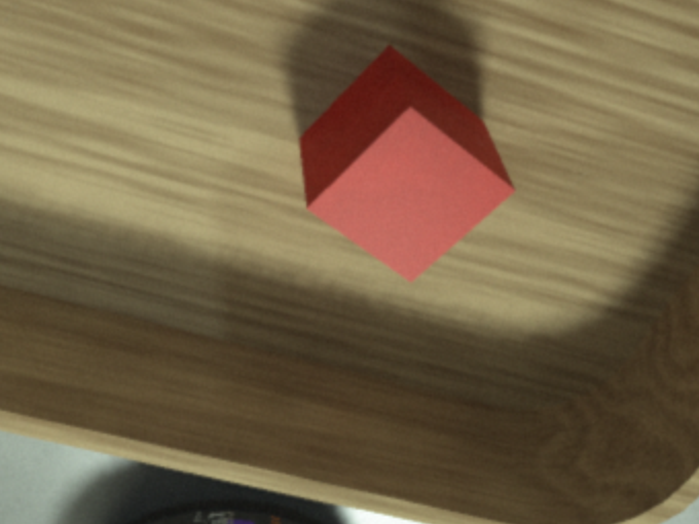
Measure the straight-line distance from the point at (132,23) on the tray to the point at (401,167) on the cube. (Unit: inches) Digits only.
2.3
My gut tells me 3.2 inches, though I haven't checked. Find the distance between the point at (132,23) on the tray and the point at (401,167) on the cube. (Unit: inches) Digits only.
2.3
